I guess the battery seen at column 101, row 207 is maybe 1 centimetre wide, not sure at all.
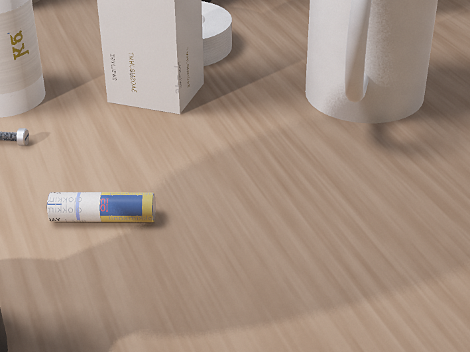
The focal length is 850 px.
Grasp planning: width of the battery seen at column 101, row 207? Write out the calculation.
Depth ≈ 40.4 cm
Opposite edges: (100, 222), (101, 192)
Apparent size = √((101 - 100)² + (222 - 192)²) = 30 px
True size = depth × apparent size / focal length = 40.4 × 30 / 850 = 1.4 cm
